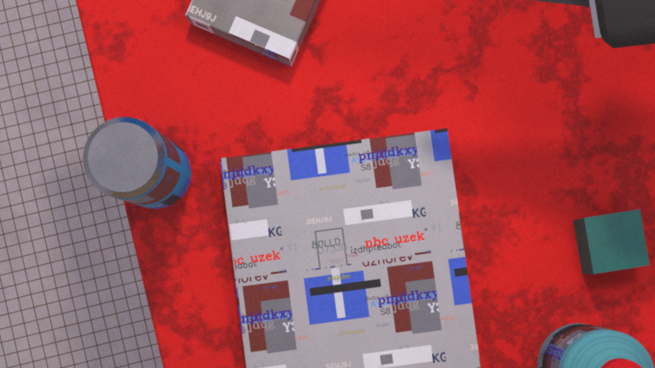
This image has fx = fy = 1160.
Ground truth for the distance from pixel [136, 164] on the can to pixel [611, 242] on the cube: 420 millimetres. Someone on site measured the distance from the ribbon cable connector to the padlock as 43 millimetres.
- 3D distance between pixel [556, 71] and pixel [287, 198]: 279 millimetres.
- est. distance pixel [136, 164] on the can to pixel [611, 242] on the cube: 420 millimetres.
